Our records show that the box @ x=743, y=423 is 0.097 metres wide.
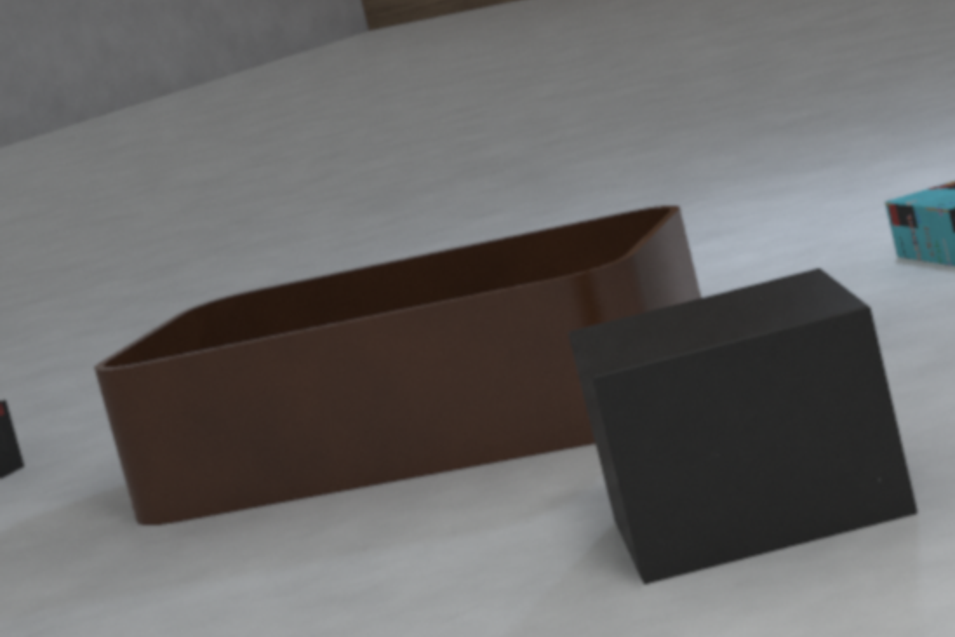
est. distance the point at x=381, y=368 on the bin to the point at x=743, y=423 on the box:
0.275 metres
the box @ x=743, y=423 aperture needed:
0.097 metres
